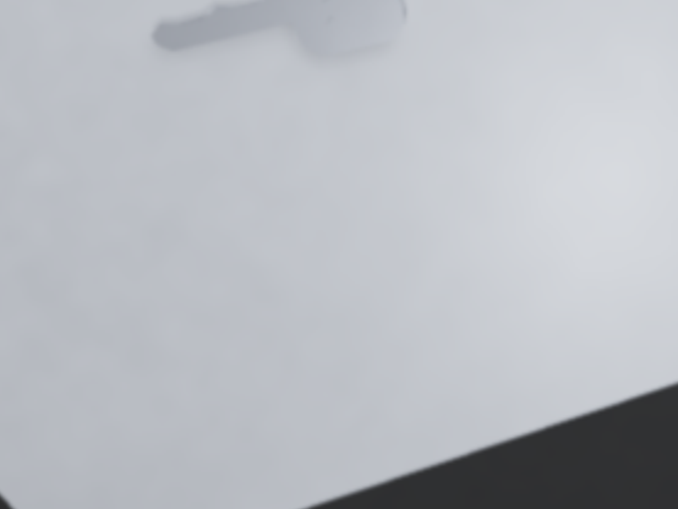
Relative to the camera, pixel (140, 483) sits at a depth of 36.4 centimetres.
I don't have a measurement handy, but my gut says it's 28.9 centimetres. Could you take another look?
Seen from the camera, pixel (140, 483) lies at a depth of 36.4 centimetres.
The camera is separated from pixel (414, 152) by 29.4 centimetres.
